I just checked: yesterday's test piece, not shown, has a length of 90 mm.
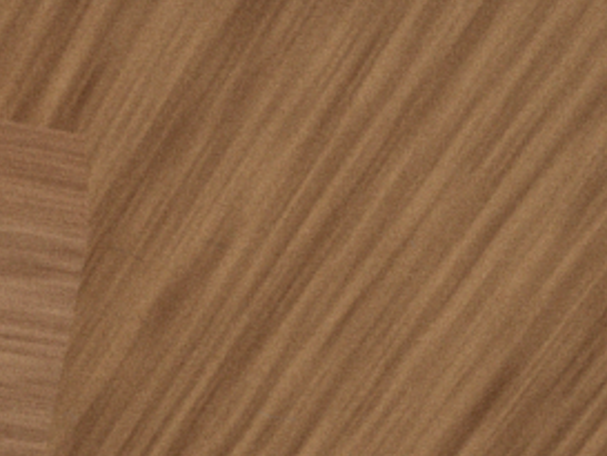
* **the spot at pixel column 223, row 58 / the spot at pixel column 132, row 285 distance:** 53 mm.
